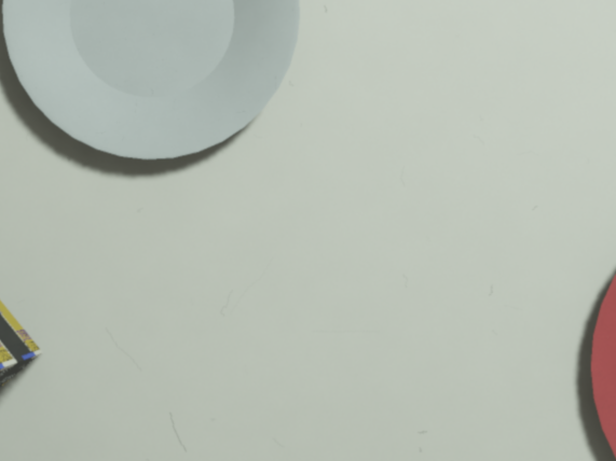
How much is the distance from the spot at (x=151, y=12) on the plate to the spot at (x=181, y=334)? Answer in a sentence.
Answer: That's roughly 7 inches.
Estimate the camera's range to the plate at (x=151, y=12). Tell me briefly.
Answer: Close to 35 inches.
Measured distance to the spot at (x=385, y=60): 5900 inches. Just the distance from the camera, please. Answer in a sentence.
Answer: It looks closer to 35.5 inches, so I'd double-check that 5900 inches.
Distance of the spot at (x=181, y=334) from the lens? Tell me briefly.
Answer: 35 inches from the camera.
